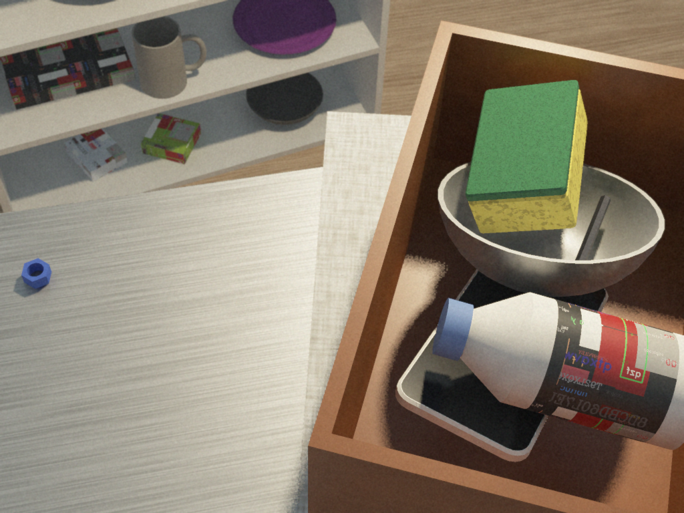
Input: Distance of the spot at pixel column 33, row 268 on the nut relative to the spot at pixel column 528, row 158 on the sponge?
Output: About 322 mm.
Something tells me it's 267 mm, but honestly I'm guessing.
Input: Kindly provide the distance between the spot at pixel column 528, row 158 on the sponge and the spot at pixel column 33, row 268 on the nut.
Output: About 322 mm.
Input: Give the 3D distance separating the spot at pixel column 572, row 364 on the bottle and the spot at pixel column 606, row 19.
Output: About 1778 mm.
